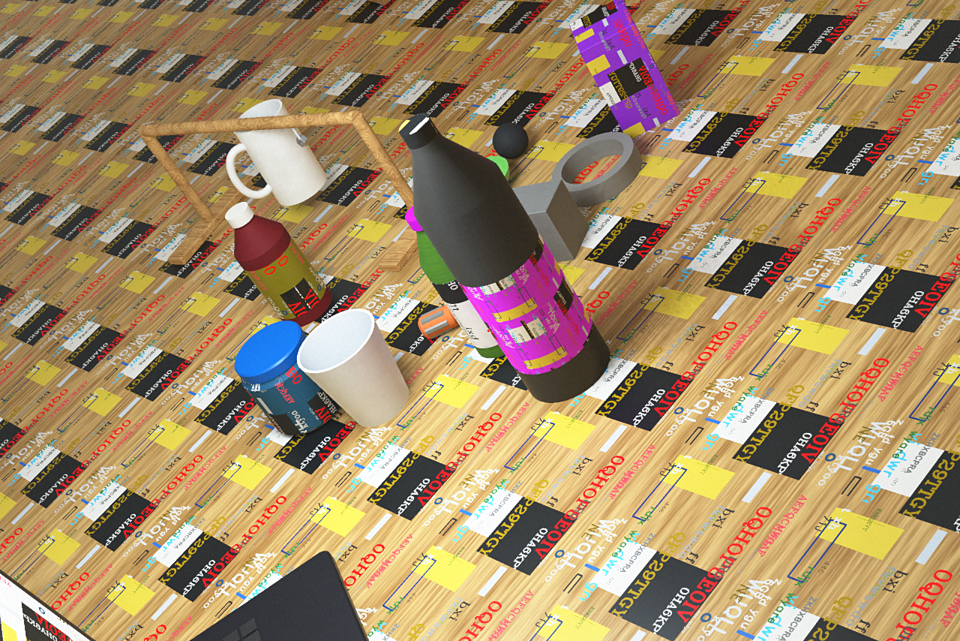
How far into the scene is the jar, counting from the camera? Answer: Looks like 1.68m.
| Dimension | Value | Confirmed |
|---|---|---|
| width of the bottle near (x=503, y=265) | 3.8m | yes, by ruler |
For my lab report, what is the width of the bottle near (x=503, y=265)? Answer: About 0.09m, going by the photo. Is 3.8m a typo?
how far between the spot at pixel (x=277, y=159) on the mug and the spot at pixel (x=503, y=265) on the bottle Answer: They're about 0.62m apart.
